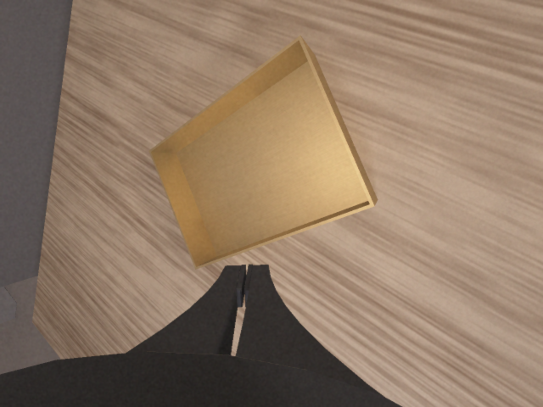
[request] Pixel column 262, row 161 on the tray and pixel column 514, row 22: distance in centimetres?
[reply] Approx. 20.3 cm
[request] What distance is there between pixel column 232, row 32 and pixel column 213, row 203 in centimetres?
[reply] Approx. 17.6 cm
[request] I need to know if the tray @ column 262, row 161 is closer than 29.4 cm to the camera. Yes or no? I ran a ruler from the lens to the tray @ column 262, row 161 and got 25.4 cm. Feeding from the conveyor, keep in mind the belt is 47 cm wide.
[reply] Yes
